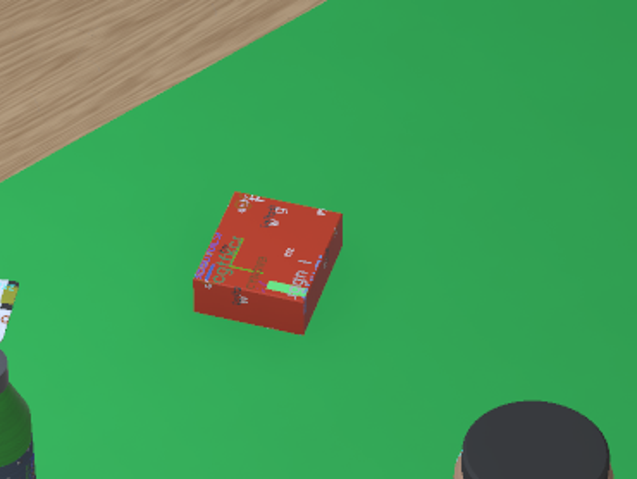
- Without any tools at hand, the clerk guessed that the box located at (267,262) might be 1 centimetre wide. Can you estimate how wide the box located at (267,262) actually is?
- About 7 centimetres.
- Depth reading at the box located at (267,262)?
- About 189 centimetres.
